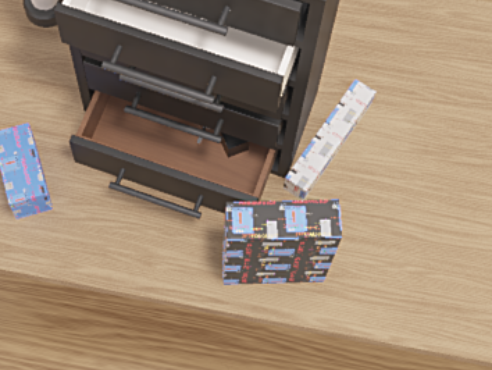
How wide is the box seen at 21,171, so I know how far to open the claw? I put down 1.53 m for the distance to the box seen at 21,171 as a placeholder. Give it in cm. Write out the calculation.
Depth ≈ 159.0 cm
Opposite edges: (3, 176), (41, 166)
Size in the image = √((41 − 3)² + (176 − 166)²) = 39 px
Focal length ≈ 1050 px
Actual size = depth × size in the image ÷ focal length = 159.0 × 39 ÷ 1050 = 5.9 cm
